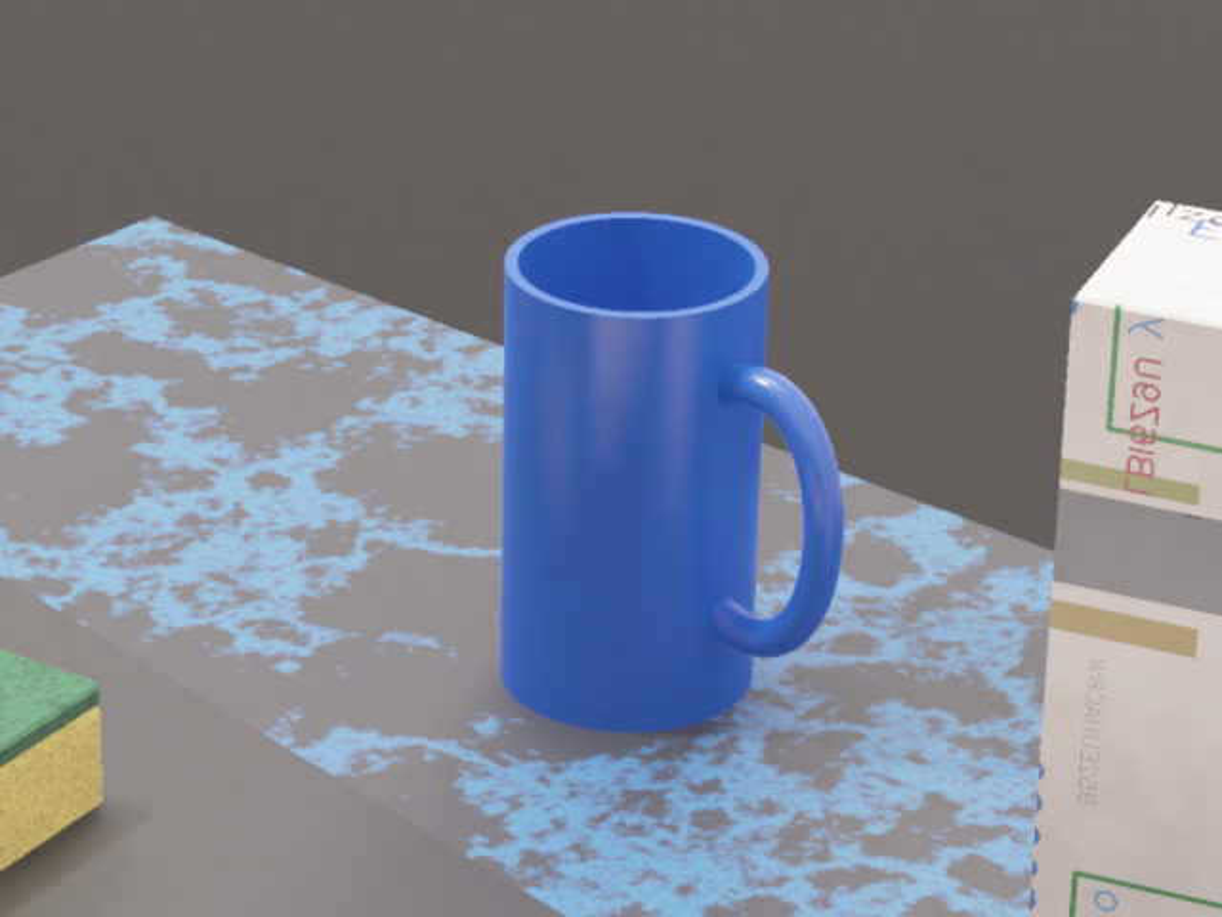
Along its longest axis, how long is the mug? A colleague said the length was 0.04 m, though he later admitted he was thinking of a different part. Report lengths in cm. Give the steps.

Distance from the camera ≈ 117.3 cm
Edge pixels: (672, 216), (672, 728)
Size in the image = 728 - 216 = 512 px
Focal length ≈ 4620 px
True size = distance from the camera · size in the image / focal length = 117.3 · 512 / 4620 = 13.0 cm
